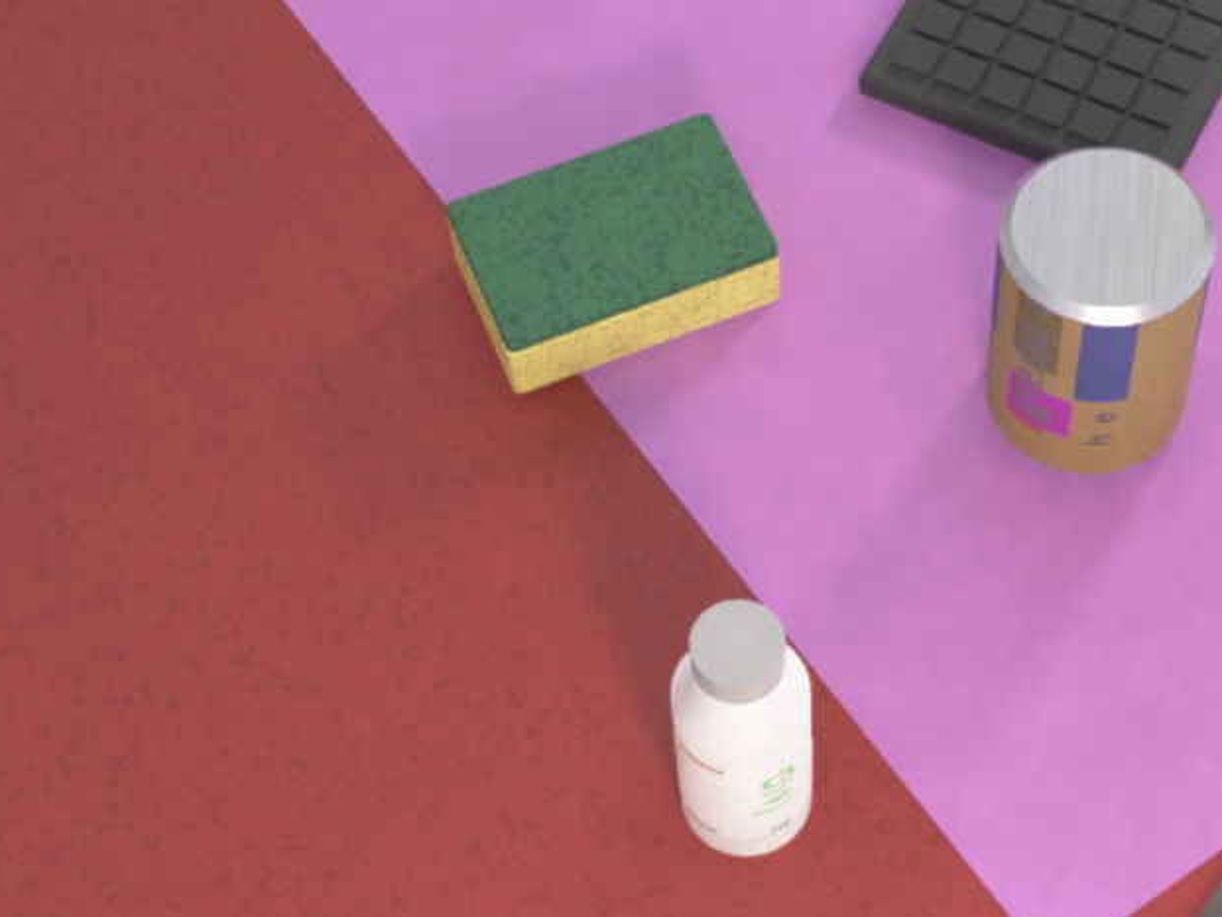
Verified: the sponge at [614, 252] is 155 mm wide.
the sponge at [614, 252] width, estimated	155 mm
